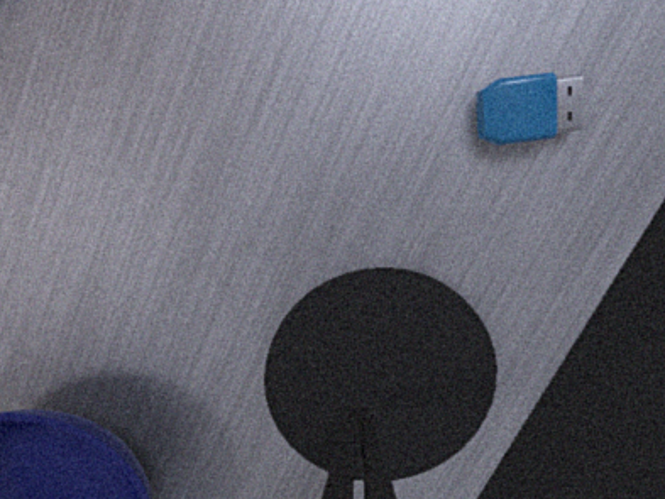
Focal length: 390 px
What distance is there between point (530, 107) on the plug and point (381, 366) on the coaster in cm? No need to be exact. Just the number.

11

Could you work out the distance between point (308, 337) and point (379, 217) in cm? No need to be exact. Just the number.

5

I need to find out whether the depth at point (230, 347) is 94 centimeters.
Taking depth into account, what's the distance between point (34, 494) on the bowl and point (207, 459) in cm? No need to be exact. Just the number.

7

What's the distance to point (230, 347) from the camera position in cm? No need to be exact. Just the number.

16

